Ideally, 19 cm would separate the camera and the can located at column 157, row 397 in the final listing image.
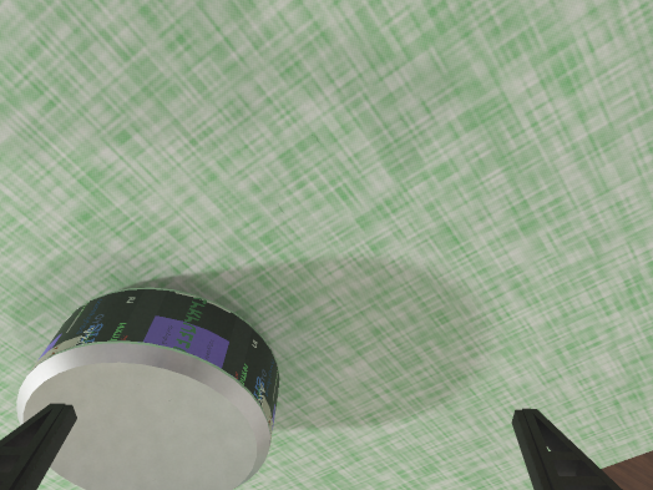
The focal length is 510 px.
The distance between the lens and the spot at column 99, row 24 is 13.7 cm.
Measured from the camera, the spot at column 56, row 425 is 10.9 cm away.
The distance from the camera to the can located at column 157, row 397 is 16.4 cm.
